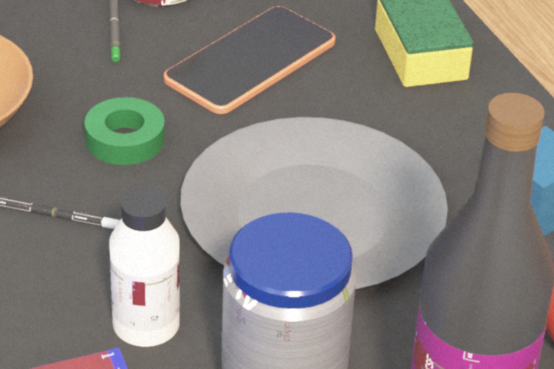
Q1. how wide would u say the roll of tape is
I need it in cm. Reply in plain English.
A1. Roughly 6.3 centimeters.

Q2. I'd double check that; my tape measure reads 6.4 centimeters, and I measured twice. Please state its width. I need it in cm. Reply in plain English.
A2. I'll go with the given 6.4 centimeters.

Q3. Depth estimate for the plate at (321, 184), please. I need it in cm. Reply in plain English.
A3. 130.2 centimeters.

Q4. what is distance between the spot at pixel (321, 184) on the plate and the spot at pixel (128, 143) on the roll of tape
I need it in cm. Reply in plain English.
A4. Straight line: 15.9 centimeters.

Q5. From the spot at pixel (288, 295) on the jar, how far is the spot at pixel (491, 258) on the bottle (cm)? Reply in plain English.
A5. 14.8 centimeters

